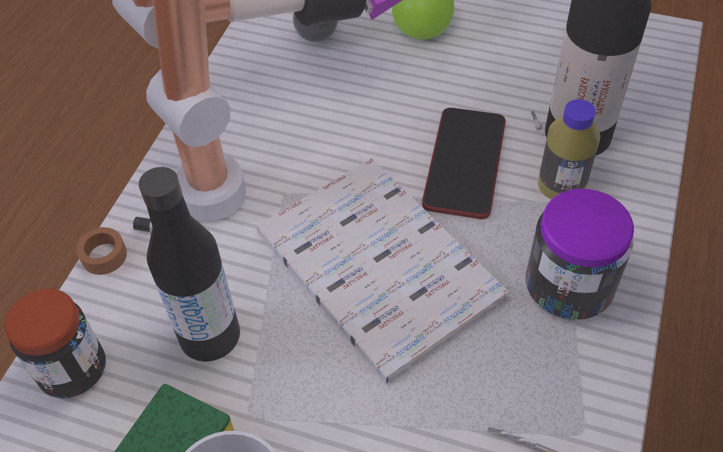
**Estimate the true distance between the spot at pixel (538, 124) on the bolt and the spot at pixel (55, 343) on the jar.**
57.1 cm

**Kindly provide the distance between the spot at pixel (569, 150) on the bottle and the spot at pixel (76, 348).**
50.7 cm

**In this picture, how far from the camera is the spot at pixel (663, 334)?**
159.8 cm

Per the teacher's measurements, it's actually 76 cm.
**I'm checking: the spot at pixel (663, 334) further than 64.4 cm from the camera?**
yep

